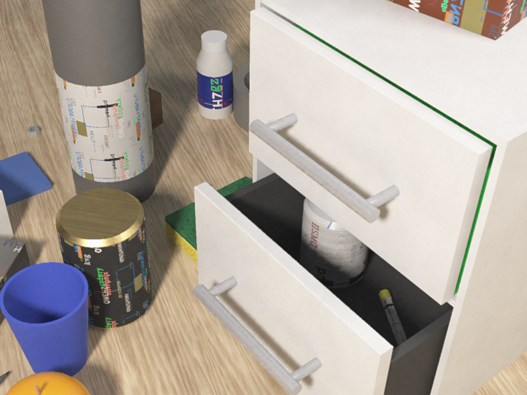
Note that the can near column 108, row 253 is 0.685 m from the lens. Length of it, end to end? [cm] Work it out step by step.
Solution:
Distance from the camera ≈ 68.5 cm (from the question)
Edge pixels: (94, 188), (118, 327)
Size in pixels = √((118 - 94)² + (327 - 188)²) = 141 px
Focal length ≈ 780 px
Physical size = distance from the camera × size in pixels / focal length = 68.5 × 141 / 780 = 12.4 cm
